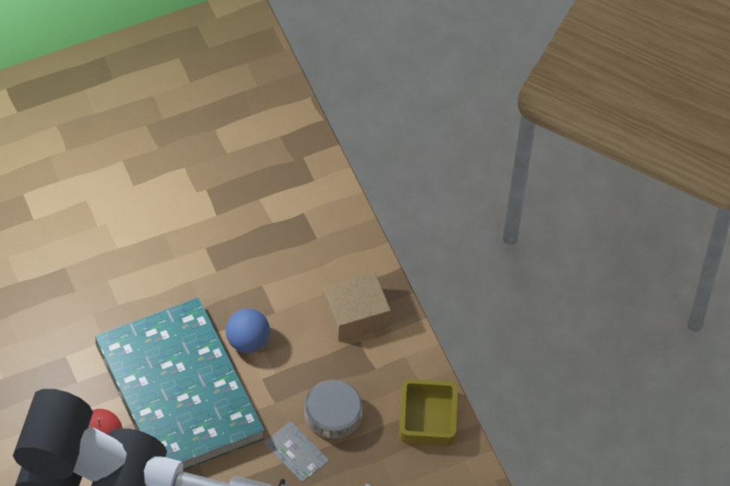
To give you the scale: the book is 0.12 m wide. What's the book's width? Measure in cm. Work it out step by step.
Real span = 12.0 cm (your figure)
Answer: 12.0 cm
